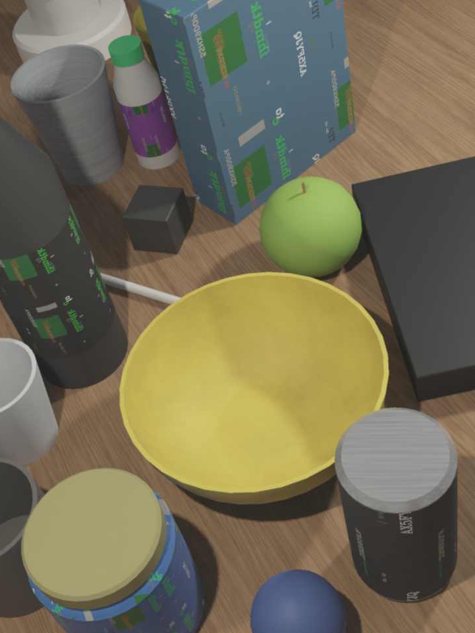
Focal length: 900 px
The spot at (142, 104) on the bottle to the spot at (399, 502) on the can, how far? 488 millimetres.
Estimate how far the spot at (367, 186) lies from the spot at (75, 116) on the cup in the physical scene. 269 millimetres.
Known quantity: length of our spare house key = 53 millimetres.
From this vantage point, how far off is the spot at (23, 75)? 841 millimetres.
